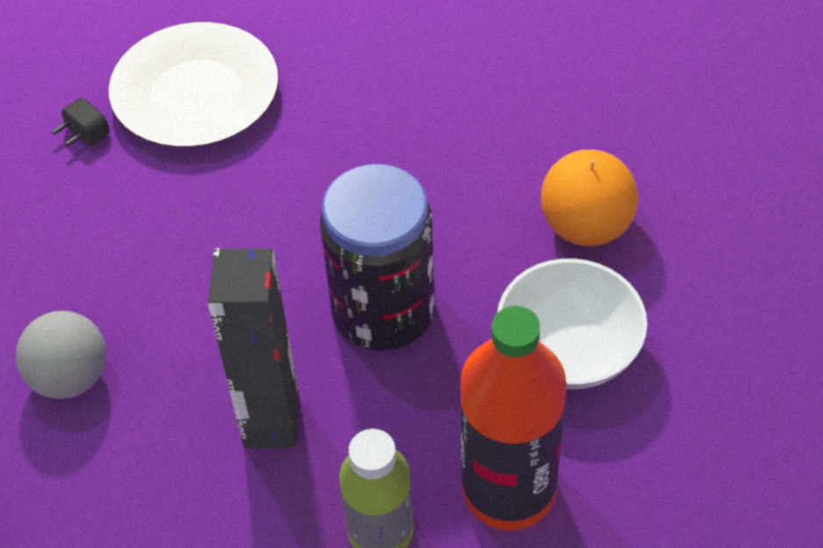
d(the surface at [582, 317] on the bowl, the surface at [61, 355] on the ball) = 397 mm
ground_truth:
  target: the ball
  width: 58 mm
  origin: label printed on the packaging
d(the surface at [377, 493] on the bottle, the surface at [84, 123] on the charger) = 430 mm
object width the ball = 58 mm
